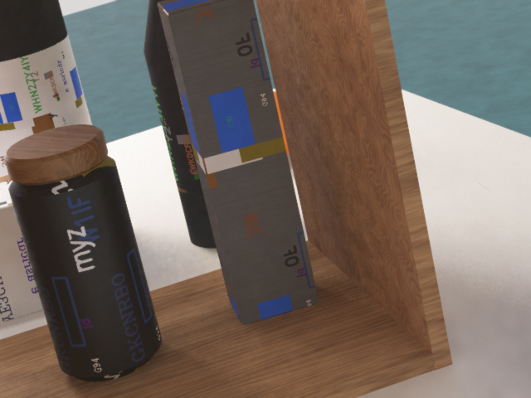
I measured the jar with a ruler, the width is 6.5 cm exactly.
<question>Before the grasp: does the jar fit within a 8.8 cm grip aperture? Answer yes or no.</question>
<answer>yes</answer>
